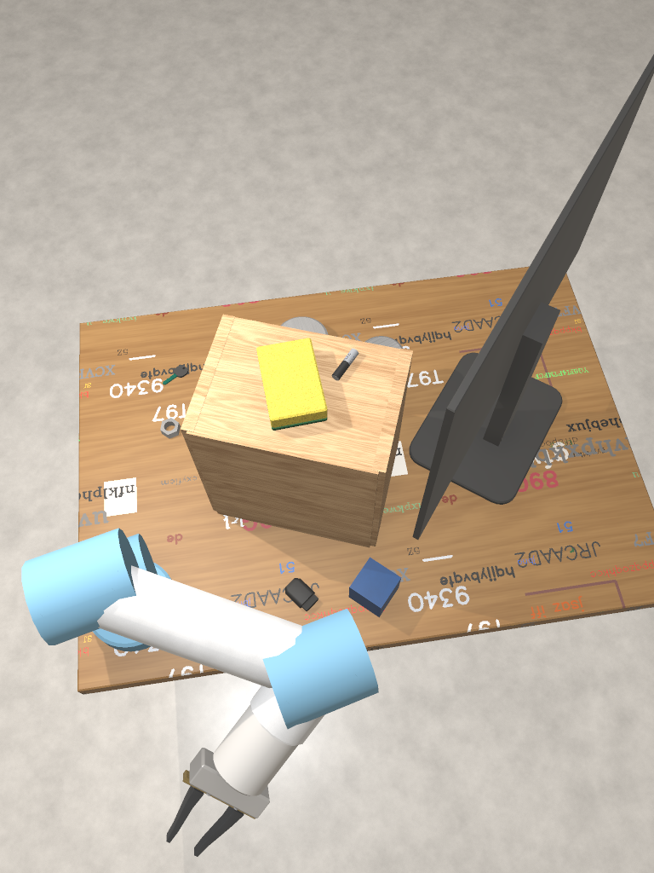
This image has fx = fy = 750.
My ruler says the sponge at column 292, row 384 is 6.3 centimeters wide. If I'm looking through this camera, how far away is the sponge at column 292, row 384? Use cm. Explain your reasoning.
Physical size = 6.3 cm (from the question)
Edge pixels: (264, 389), (320, 378)
Size in the image = √((320 - 264)² + (389 - 378)²) = 57 px
Distance = focal length · physical size / size in the image = 750 · 6.3 / 57 = 82.9 cm
